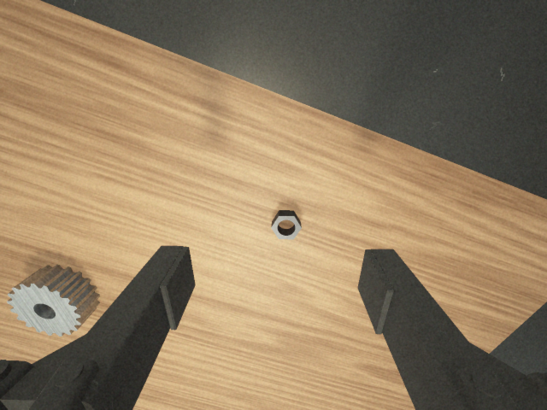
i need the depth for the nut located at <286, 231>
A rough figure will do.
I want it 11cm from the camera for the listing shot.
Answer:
15cm
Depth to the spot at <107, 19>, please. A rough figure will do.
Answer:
12cm
